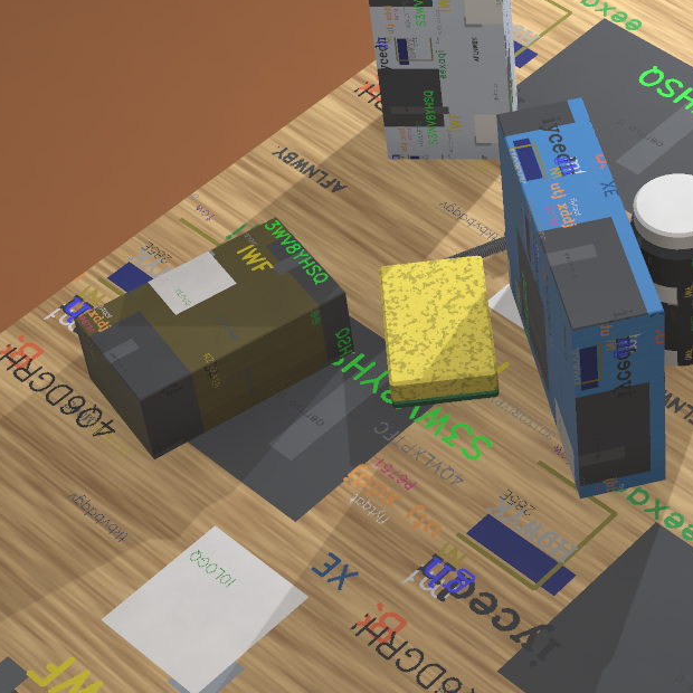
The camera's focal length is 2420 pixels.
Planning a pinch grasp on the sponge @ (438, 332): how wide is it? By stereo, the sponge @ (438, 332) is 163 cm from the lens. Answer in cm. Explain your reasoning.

Depth: about 163.0 cm (as stated)
Opposite edges: (386, 337), (491, 326)
Size in the image = sqrt((491 - 386)^2 + (337 - 326)^2) = 106 px
True size = depth * size in the image / focal length = 163.0 * 106 / 2420 = 7.1 cm
